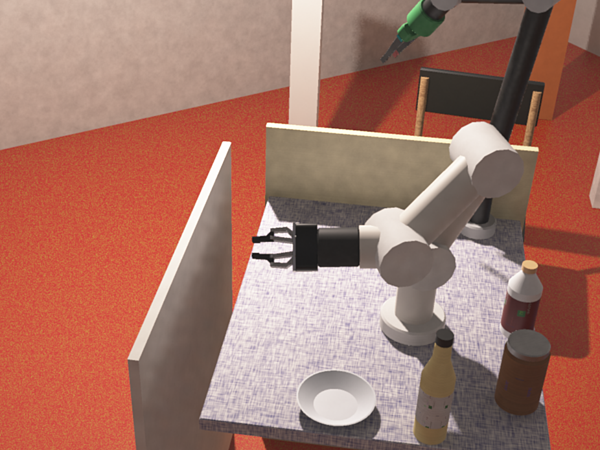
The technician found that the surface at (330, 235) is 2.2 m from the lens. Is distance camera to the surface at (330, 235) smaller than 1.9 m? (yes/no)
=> No.
